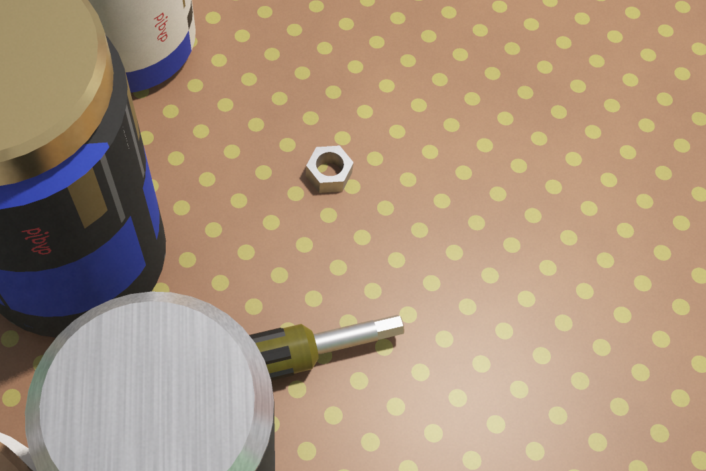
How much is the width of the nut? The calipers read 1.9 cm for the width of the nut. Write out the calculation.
True span ≈ 1.9 cm, as given
No estimate is needed, so the answer is 1.9 cm.
